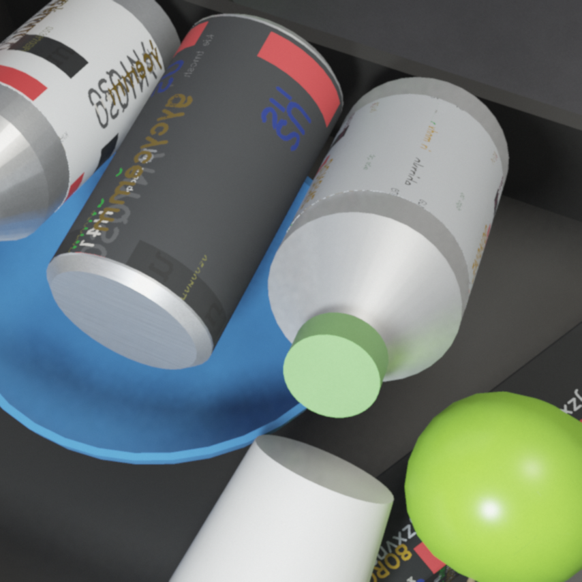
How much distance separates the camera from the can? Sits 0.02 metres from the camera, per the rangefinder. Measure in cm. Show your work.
0.02 metres can't be right, so I'll go by the picture.
Actual size ≈ 13.3 cm
Endpoints: (109, 347), (283, 27)
Size in the image = √((283 - 109)² + (347 - 27)²) = 364 px
Focal length ≈ 1700 px
Depth = focal length · actual size / size in the image = 1700 · 13.3 / 364 = 62.1 cm
